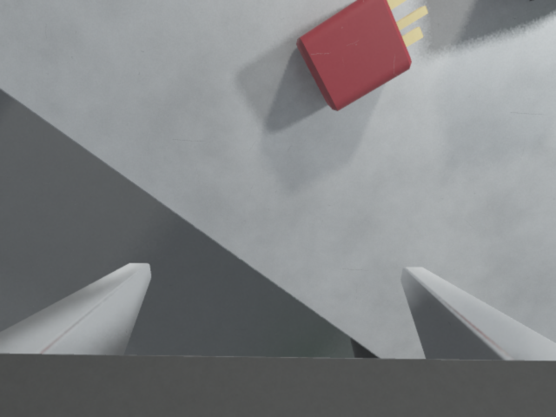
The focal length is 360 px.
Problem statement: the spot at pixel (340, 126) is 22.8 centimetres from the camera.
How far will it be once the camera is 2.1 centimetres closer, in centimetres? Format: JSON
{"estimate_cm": 20.7}
